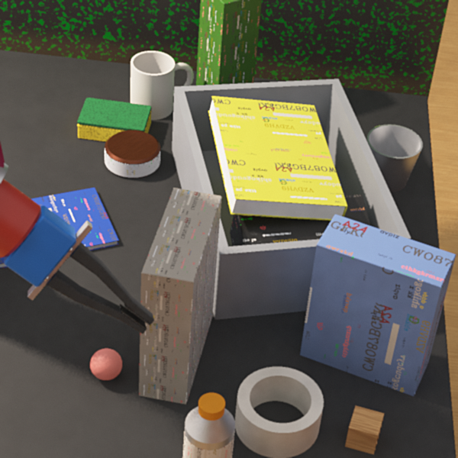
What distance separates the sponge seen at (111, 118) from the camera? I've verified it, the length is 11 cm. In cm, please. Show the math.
Real size: about 11.0 cm (from the question)
Edge pixels: (79, 117), (148, 126)
Size in pixels = sqrt((148 - 79)^2 + (126 - 117)^2) = 70 px
Focal length: about 1170 px
Distance = focal length * real size / size in pixels = 1170 * 11.0 / 70 = 183.9 cm
